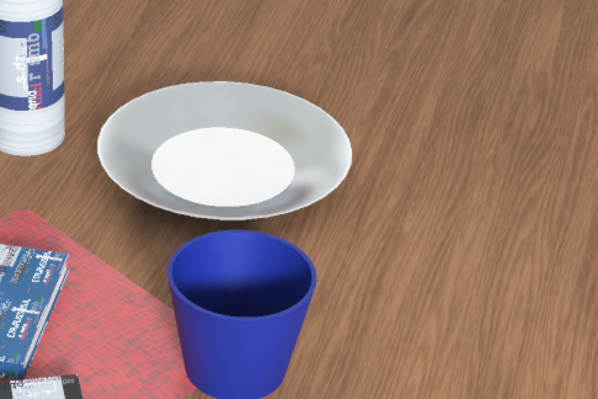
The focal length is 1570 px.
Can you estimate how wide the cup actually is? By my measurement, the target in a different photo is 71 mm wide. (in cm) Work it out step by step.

Depth ~ 95.0 cm
Opposite edges: (170, 292), (297, 334)
Size in the image = sqrt((297 - 170)**2 + (334 - 292)**2) = 134 px
Real size = depth * size in the image / focal length = 95.0 * 134 / 1570 = 8.1 cm
